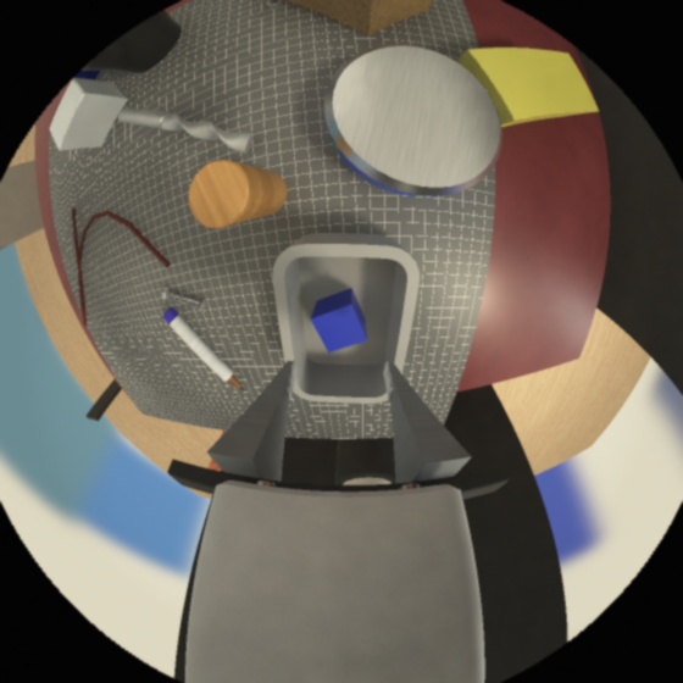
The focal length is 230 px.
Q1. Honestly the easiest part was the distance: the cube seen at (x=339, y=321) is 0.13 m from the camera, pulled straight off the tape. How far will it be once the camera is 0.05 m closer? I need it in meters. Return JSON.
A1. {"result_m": 0.08}

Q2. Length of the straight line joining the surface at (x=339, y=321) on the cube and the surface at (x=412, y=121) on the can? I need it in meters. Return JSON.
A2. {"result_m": 0.109}

